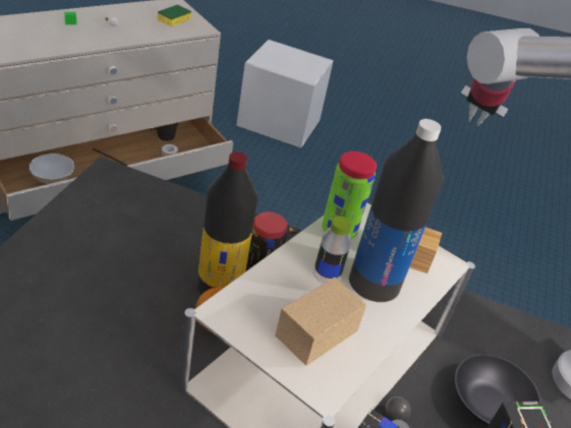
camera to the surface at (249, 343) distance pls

97cm

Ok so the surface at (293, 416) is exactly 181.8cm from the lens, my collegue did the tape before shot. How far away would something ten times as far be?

1818cm

